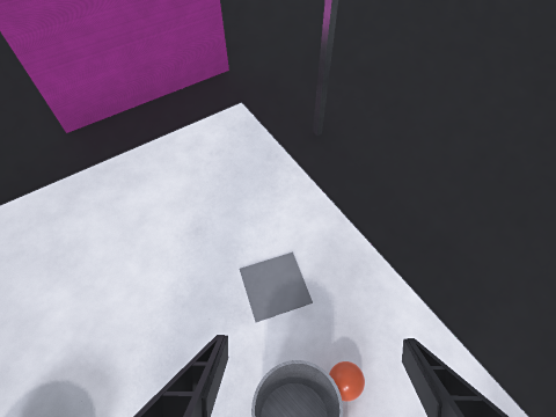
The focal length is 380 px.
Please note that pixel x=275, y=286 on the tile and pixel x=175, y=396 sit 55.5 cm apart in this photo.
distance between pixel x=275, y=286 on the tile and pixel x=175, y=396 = 55.5 cm.
